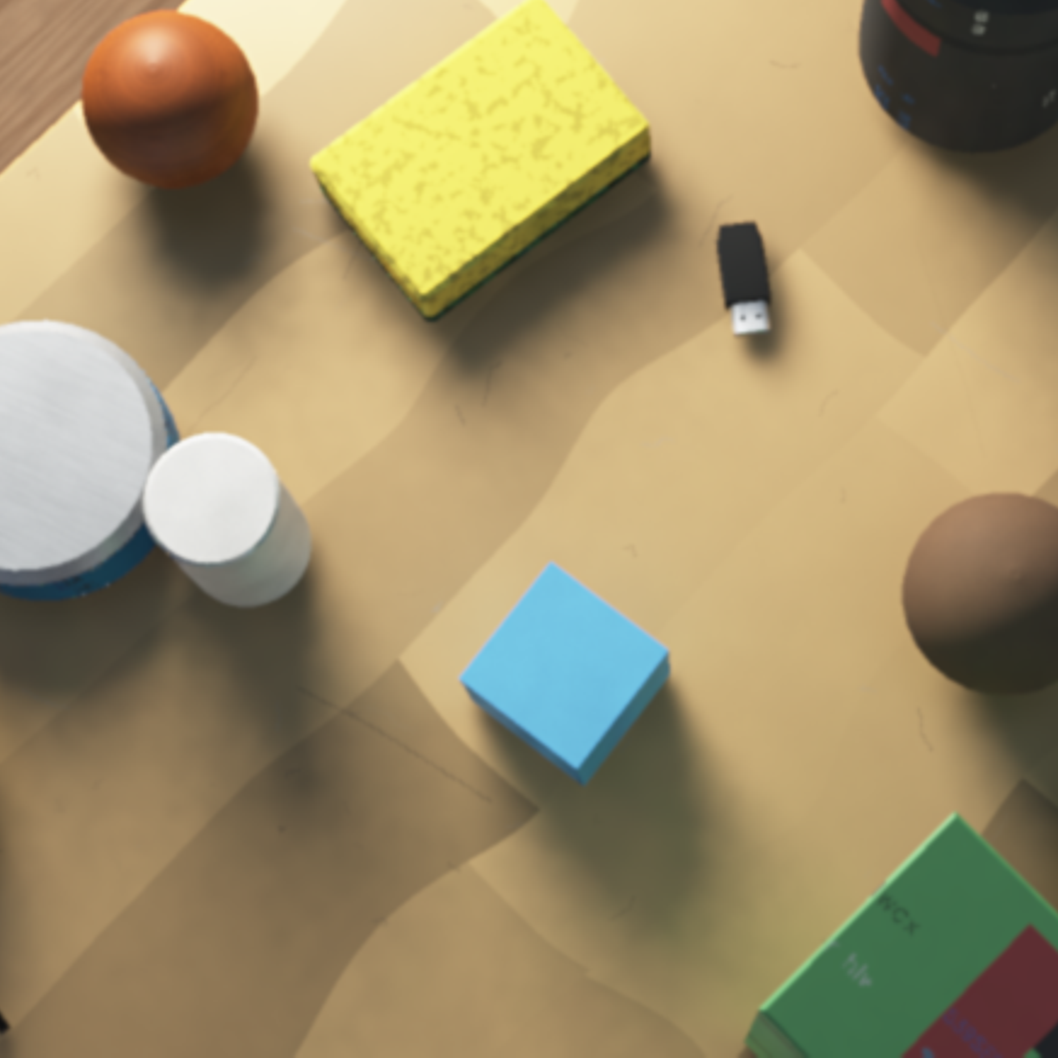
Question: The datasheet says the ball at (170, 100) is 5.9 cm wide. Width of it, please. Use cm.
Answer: 5.9 cm.

